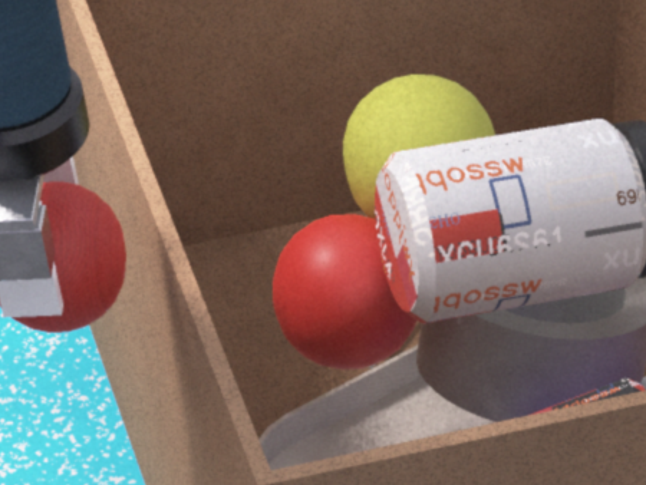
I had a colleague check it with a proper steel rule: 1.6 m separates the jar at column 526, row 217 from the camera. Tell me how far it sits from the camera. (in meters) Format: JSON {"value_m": 1.6}
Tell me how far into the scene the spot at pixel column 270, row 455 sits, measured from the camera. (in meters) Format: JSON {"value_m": 1.78}
